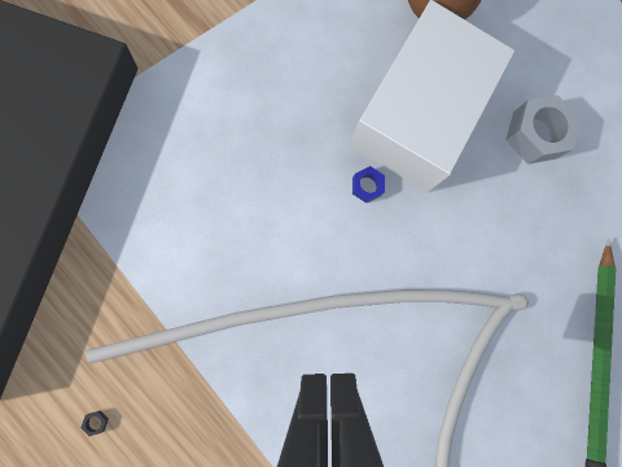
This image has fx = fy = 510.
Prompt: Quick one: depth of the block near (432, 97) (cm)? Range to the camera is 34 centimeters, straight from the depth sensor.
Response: 34 centimeters

